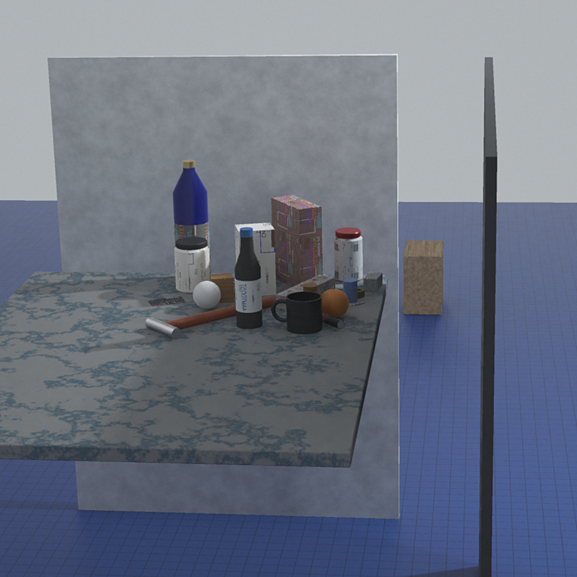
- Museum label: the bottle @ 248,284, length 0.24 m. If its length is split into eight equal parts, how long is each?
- 0.03 m
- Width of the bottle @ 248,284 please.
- ~0.06 m
